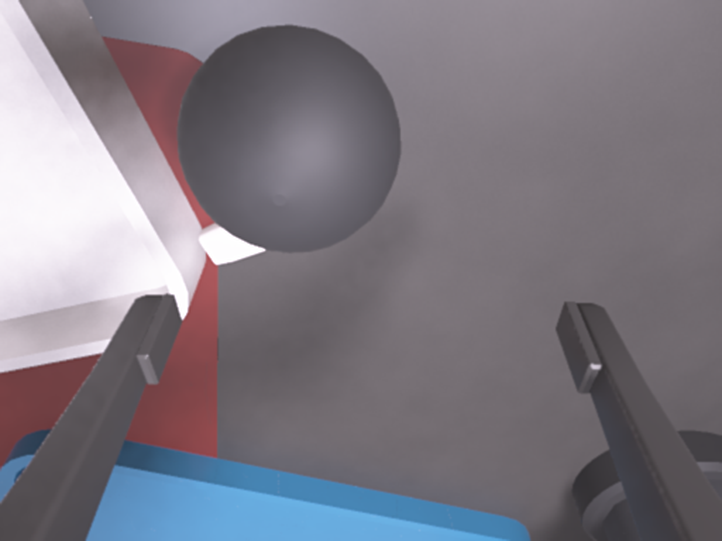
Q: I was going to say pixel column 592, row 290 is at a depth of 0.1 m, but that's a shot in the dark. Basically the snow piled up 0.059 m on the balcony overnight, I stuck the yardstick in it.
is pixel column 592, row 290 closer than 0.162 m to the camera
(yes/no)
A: no
